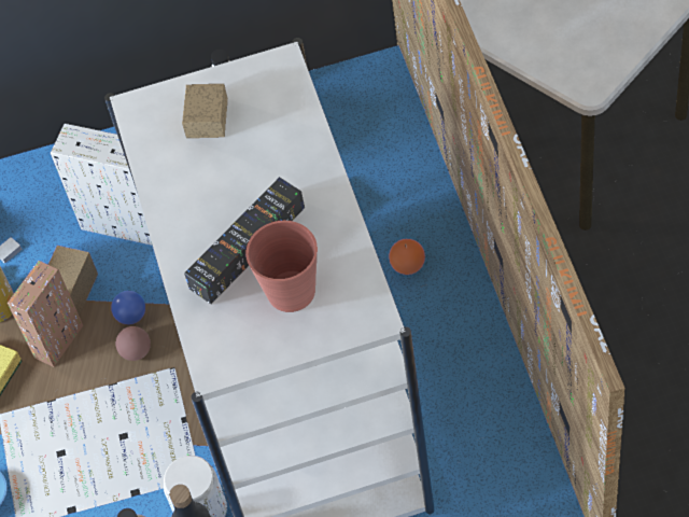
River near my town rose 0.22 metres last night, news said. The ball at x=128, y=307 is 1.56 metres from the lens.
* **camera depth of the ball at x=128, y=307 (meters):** 1.56
